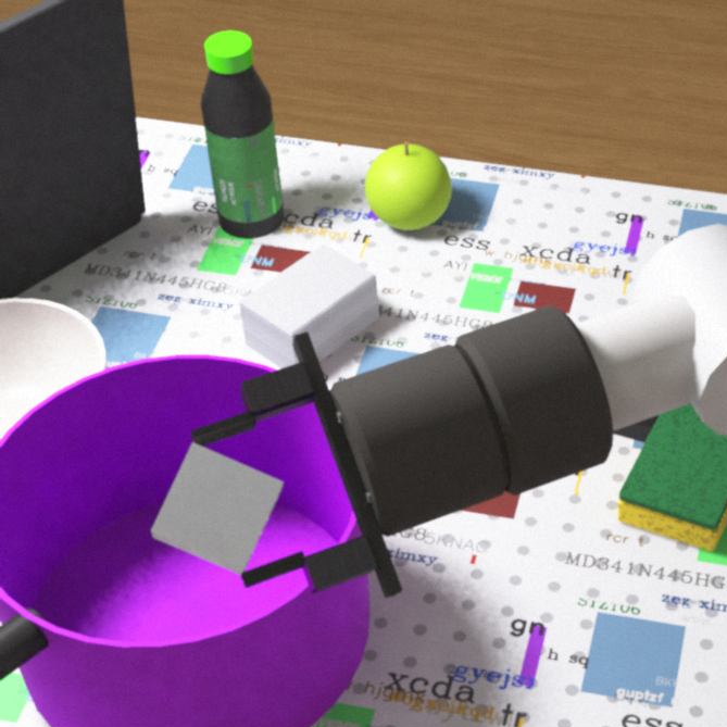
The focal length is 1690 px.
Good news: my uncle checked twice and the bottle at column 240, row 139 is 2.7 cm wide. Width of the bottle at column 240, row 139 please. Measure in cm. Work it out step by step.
True size ≈ 2.7 cm (your figure)
Answer: 2.7 cm
